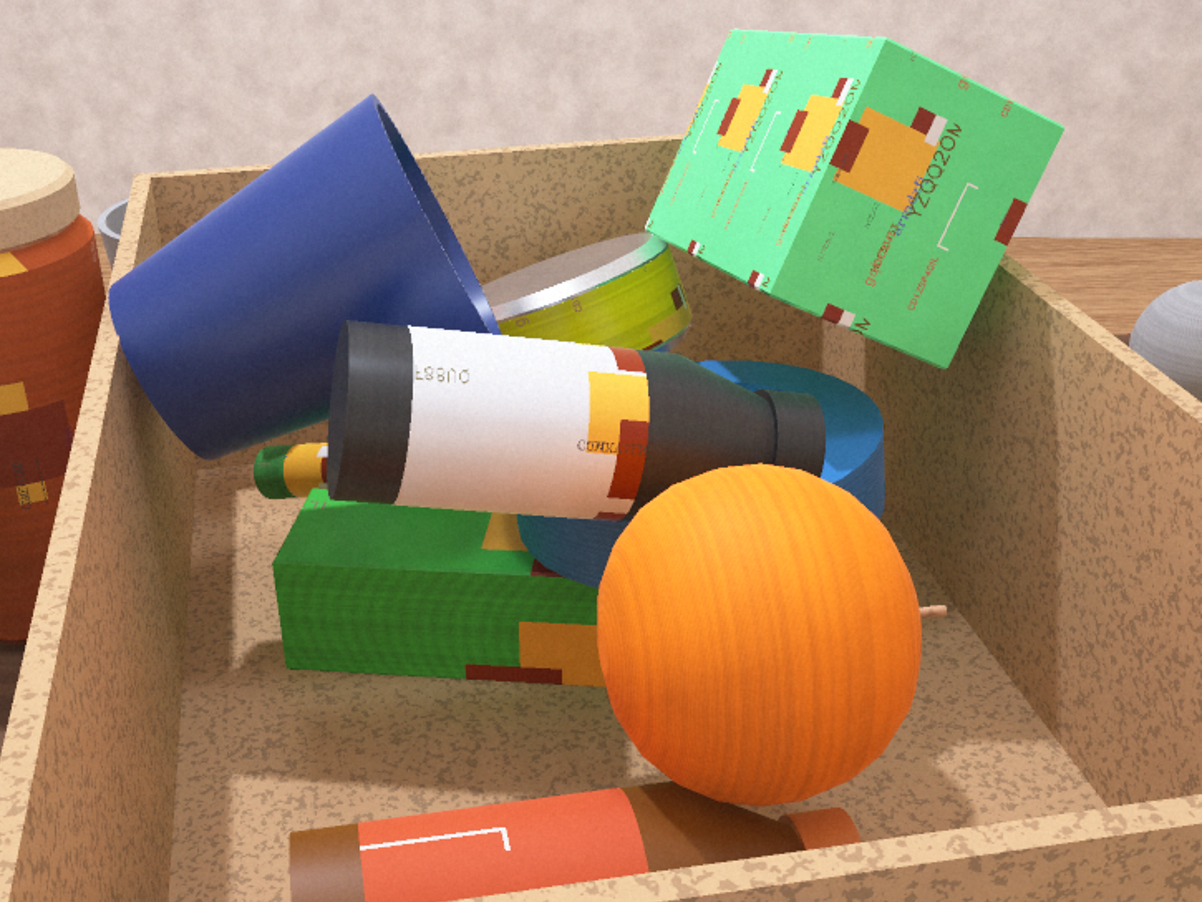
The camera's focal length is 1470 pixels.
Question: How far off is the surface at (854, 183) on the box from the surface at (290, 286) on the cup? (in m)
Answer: About 0.151m.

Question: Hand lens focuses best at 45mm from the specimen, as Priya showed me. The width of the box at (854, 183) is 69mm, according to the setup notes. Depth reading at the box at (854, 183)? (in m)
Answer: 0.374m from the camera.

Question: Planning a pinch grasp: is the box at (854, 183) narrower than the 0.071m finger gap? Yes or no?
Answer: yes

